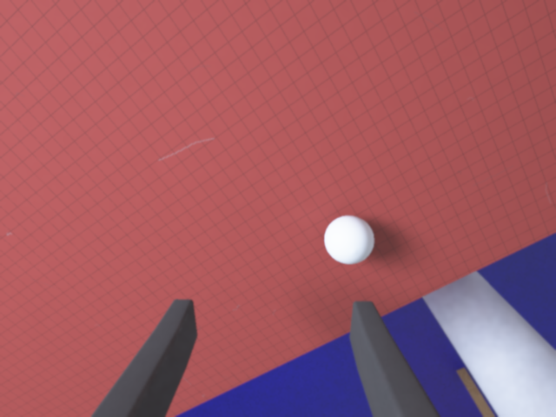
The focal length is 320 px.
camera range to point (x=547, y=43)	15 cm.
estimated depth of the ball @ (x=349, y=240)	16.3 cm.
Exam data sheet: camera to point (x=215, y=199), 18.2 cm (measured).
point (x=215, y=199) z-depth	18.2 cm.
